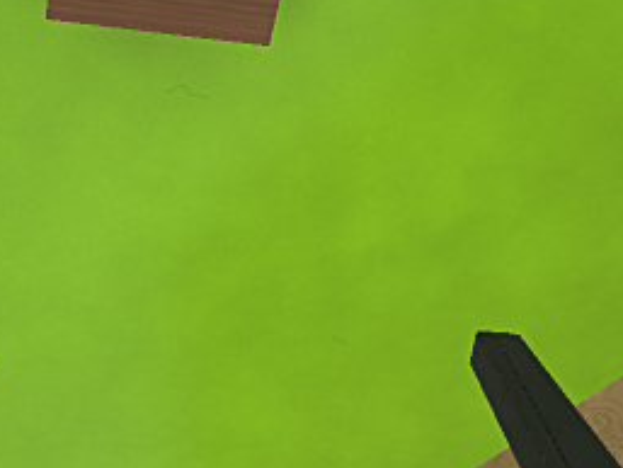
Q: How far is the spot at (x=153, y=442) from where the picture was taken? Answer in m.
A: 0.304 metres
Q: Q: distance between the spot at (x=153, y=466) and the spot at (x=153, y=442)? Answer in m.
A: 0.019 metres
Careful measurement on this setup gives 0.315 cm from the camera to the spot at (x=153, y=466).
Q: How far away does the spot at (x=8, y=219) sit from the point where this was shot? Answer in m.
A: 0.212 metres
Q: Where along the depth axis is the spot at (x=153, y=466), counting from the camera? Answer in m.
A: That 0.315 cm doesn't fit this picture. I'd estimate 0.315 metres.
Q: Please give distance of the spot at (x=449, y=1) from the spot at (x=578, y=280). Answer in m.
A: 0.149 metres
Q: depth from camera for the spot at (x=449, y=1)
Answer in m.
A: 0.206 metres
